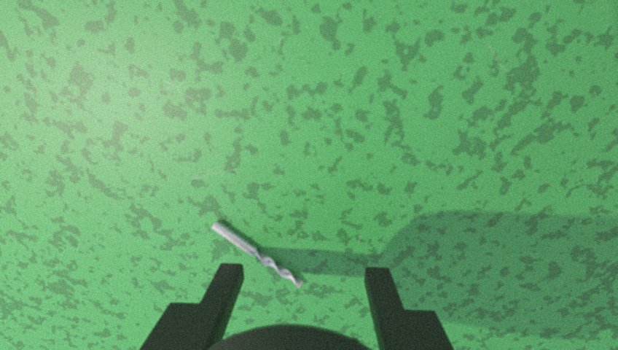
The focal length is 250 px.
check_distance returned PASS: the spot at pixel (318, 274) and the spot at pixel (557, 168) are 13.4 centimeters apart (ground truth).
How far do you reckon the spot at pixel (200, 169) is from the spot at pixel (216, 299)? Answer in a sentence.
The segment joining the spot at pixel (200, 169) and the spot at pixel (216, 299) has a length of 6.3 centimeters.
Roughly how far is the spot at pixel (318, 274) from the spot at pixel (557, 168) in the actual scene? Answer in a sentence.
In the real scene, the spot at pixel (318, 274) and the spot at pixel (557, 168) are separated by 13.4 centimeters, point to point.
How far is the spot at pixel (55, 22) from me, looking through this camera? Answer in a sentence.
The spot at pixel (55, 22) sits 11 centimeters from the camera.
